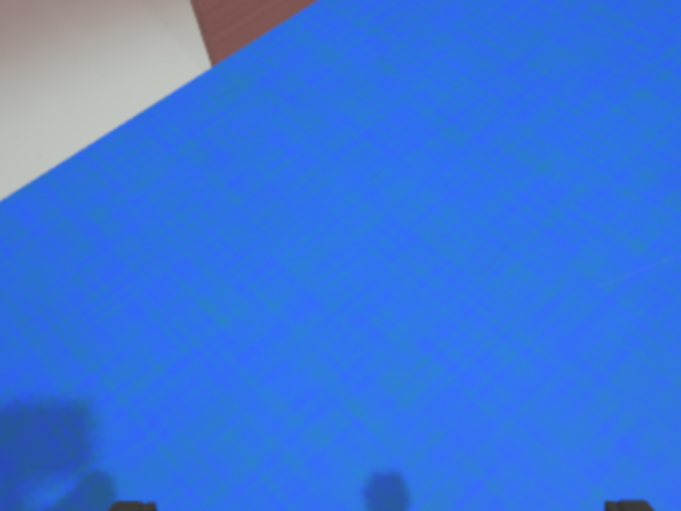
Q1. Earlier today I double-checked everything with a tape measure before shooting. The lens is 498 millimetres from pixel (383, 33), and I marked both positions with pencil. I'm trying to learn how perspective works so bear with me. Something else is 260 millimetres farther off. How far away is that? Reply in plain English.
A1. That would be 758 millimetres.

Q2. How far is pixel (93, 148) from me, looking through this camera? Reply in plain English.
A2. 462 millimetres from the camera.

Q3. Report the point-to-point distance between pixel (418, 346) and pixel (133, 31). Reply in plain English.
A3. It comes to 1844 millimetres.

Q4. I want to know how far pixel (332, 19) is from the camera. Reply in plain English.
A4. The depth is 512 millimetres.

